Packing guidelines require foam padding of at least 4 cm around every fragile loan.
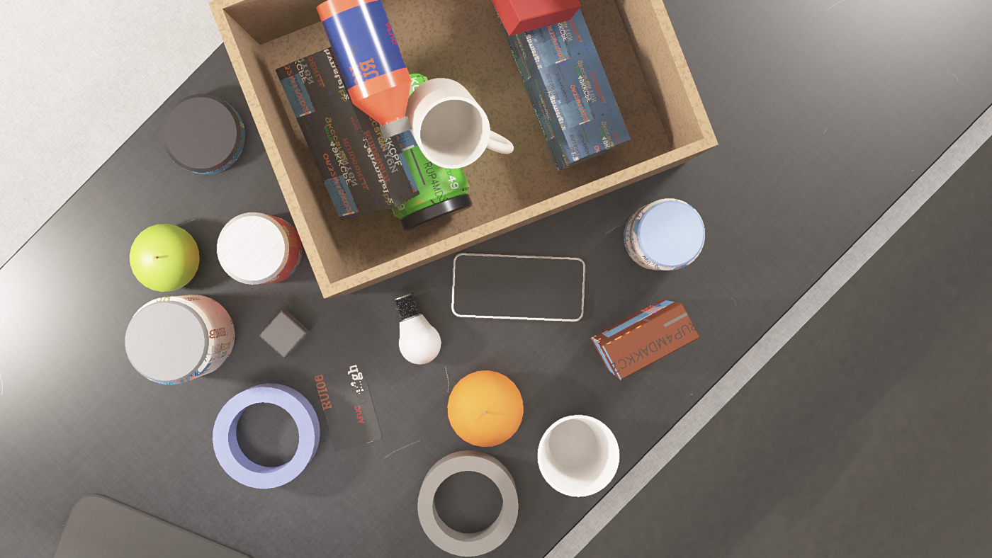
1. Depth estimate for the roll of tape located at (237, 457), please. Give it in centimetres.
The camera sees the roll of tape located at (237, 457) at a depth of 153 cm.
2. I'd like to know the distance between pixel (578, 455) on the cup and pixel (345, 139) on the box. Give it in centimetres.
From pixel (578, 455) on the cup to pixel (345, 139) on the box it is 43 cm.
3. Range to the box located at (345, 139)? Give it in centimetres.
Measured from the camera, the box located at (345, 139) is 146 cm away.
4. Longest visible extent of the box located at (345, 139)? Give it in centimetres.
The overall length of the box located at (345, 139) works out to 17 cm.
